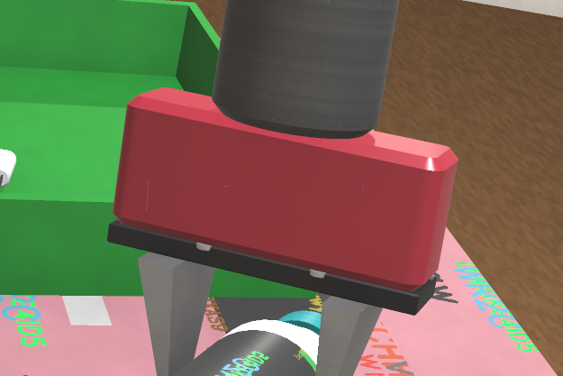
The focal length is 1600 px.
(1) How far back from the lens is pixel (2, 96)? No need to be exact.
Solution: 139 cm.
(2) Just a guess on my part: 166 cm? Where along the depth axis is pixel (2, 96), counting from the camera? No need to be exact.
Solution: 139 cm.
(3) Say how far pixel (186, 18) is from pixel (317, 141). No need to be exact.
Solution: 106 cm.
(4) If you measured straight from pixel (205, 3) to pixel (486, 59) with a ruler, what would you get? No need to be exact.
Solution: 81 cm.
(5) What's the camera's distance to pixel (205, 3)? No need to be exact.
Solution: 446 cm.
